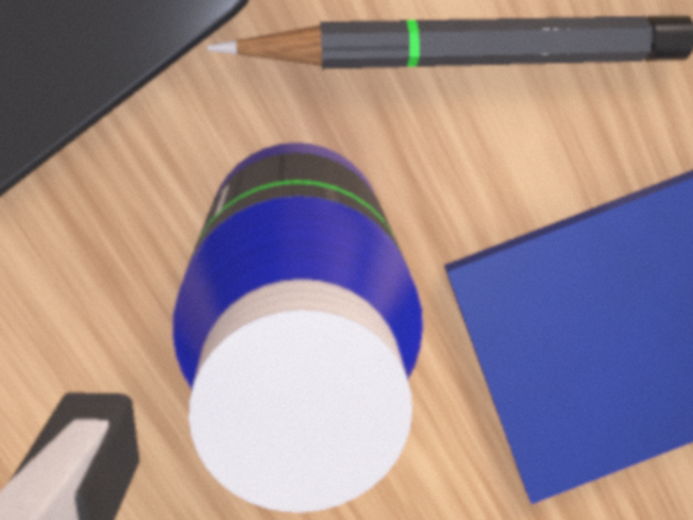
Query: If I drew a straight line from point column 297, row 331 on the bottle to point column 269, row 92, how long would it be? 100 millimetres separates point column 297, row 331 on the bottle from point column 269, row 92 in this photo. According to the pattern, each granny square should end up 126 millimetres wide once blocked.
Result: 100 millimetres
